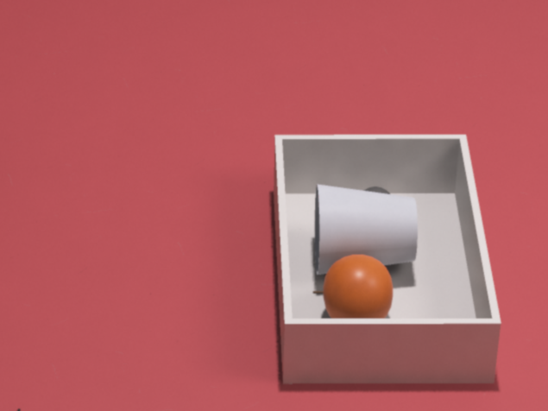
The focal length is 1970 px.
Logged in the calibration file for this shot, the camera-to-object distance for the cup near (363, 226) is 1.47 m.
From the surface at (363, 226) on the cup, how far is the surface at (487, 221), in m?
0.14 m

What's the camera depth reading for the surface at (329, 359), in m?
1.4 m

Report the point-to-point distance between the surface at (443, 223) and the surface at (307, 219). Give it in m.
0.11 m

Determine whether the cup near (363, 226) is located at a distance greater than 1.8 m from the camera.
no

